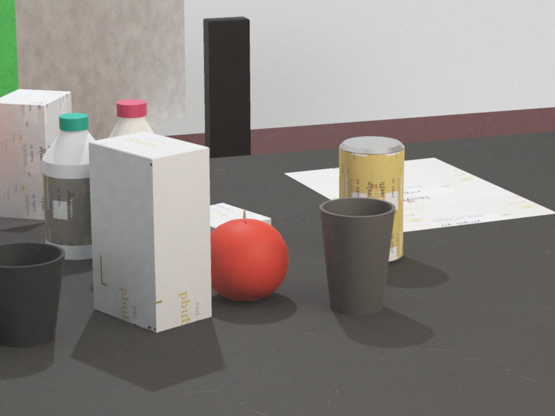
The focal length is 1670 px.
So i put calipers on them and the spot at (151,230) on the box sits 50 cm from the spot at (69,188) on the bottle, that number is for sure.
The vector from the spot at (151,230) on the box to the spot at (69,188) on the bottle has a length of 50 cm.
